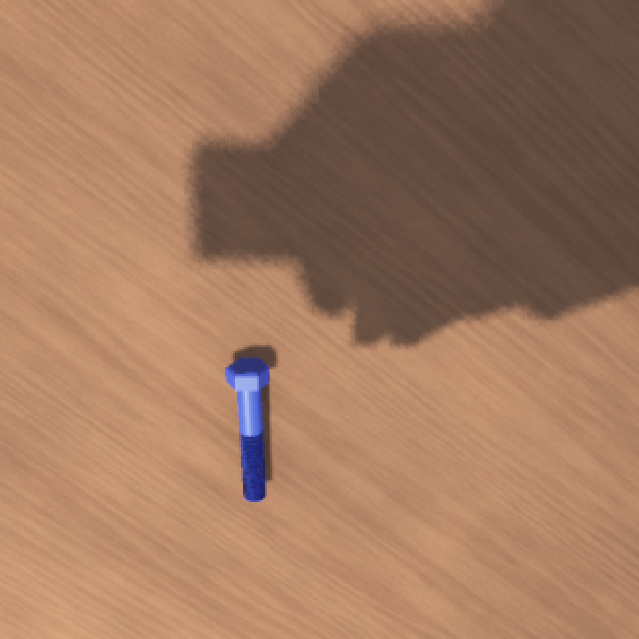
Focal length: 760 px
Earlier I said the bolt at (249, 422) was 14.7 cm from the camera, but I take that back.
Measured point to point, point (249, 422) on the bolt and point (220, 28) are 9.2 cm apart.
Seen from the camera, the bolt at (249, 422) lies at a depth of 18.7 cm.
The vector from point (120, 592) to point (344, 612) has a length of 6.4 cm.
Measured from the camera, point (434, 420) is 19.7 cm away.
